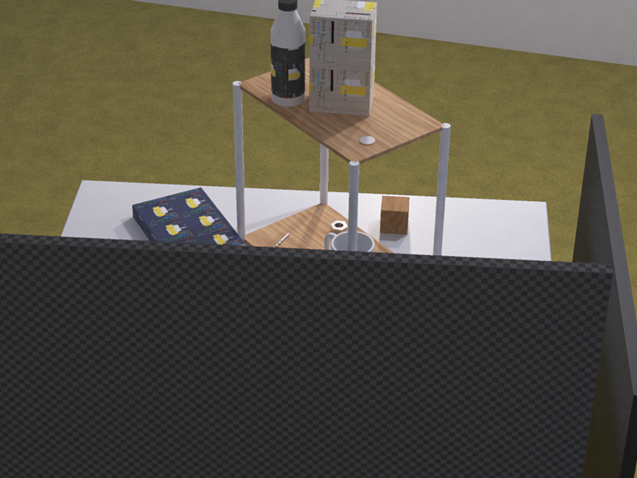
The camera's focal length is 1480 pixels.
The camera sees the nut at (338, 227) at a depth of 2.61 metres.
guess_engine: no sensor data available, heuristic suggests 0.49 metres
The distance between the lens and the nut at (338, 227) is 2.61 metres.
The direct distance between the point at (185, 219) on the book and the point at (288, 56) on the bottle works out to 0.43 metres.
